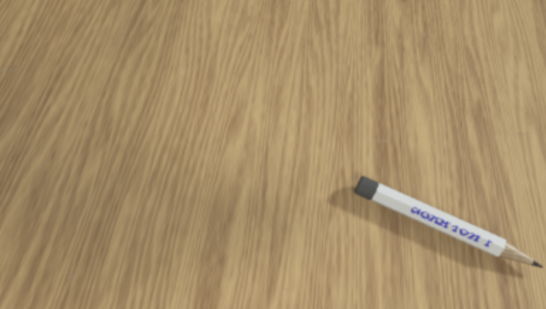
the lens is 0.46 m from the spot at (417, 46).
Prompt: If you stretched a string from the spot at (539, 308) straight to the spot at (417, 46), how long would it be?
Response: roughly 0.239 m

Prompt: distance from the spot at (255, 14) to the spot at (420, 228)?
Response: roughly 0.231 m

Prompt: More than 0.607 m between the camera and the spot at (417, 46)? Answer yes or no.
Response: no

